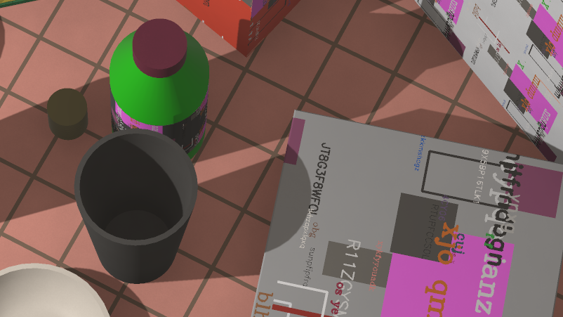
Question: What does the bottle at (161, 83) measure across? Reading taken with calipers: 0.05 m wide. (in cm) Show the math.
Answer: Actual span ≈ 5.0 cm (as stated)
Answer: 5.0 cm
